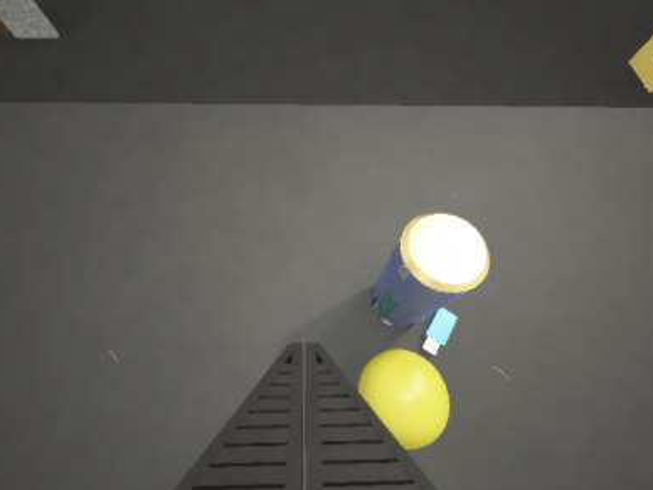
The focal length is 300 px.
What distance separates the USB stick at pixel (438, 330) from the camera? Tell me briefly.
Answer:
Estimated at 11.3 inches.
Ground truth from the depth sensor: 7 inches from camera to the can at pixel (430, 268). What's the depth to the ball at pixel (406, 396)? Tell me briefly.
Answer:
That's 8.4 inches.
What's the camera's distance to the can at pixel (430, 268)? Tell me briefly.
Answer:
From what you told me, 7 inches.
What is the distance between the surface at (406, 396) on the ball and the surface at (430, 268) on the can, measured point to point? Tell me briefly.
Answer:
Straight line: 3.8 inches.
